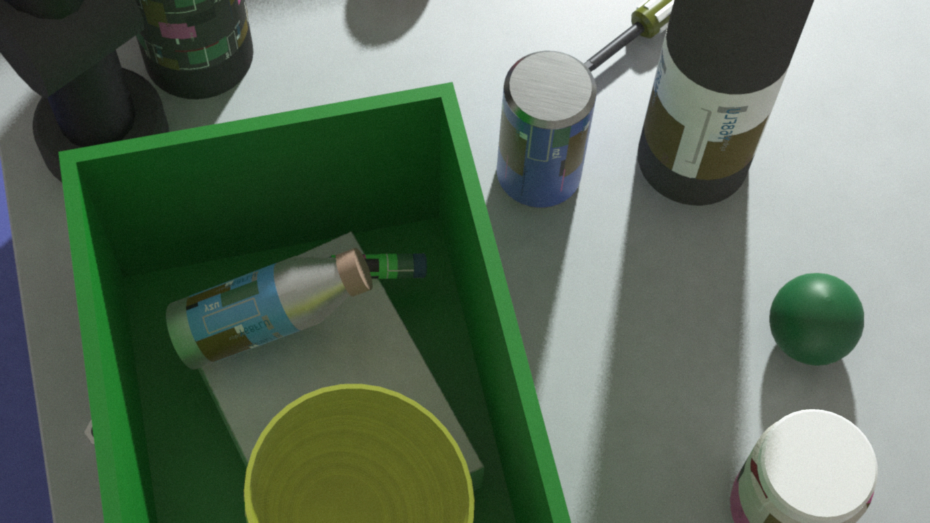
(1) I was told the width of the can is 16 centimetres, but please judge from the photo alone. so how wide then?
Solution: 6 centimetres
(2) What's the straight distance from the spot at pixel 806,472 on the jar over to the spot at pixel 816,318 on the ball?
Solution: 13 centimetres
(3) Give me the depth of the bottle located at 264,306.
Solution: 97 centimetres
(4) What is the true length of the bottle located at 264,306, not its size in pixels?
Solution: 14 centimetres
